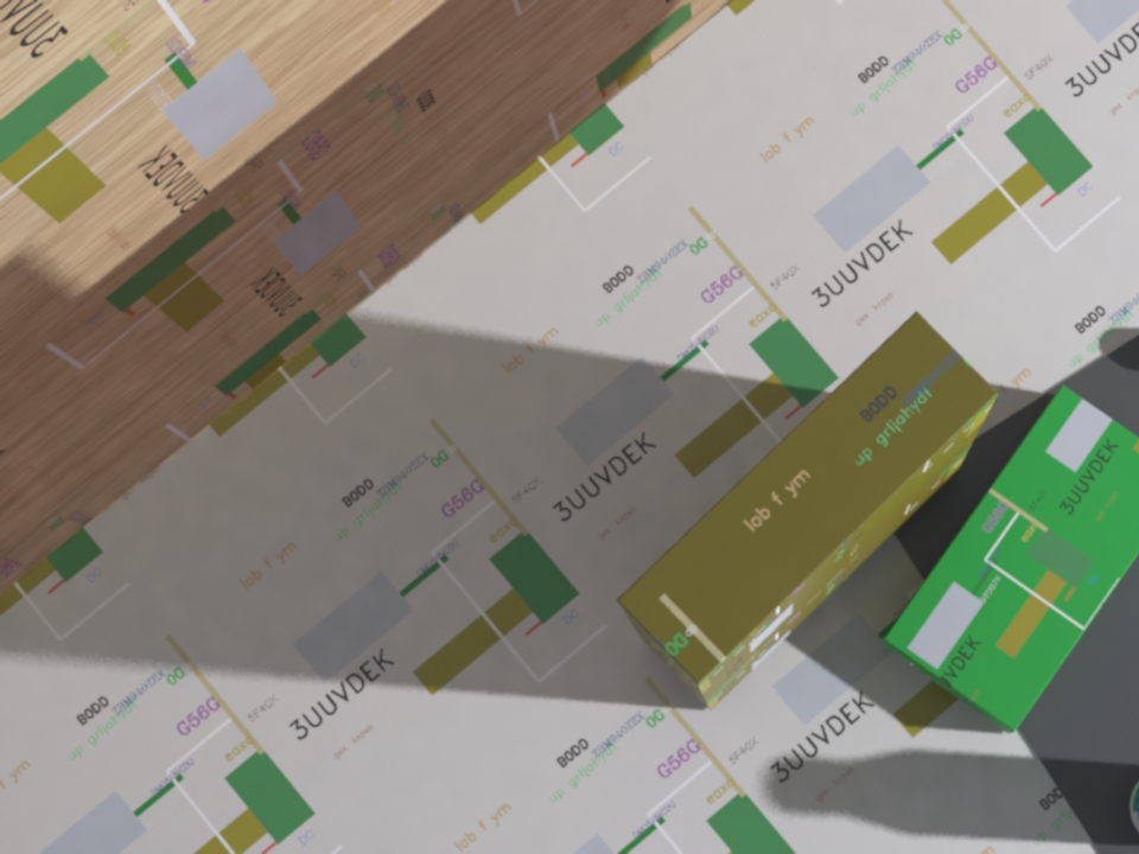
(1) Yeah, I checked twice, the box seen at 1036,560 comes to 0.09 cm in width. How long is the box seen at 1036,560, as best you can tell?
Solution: 0.18 meters, roughly.
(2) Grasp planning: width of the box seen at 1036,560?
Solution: It looks closer to 0.09 meters, so I'd double-check that 0.09 cm.
